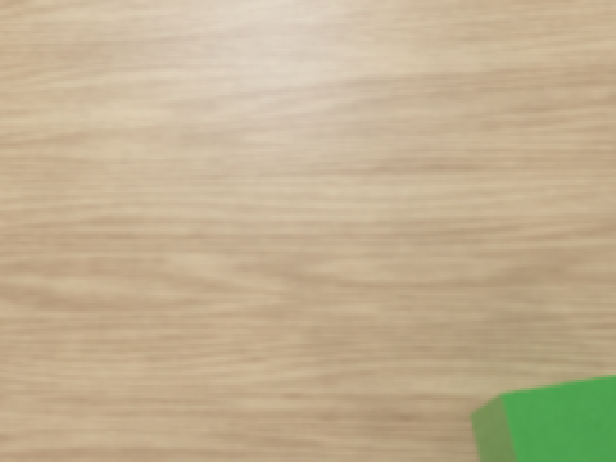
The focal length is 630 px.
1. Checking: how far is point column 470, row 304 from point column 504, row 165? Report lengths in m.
0.063 m
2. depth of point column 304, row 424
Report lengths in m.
0.247 m
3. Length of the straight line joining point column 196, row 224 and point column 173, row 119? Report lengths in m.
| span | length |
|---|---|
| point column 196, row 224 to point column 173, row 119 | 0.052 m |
0.052 m
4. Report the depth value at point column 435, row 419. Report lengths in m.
0.225 m
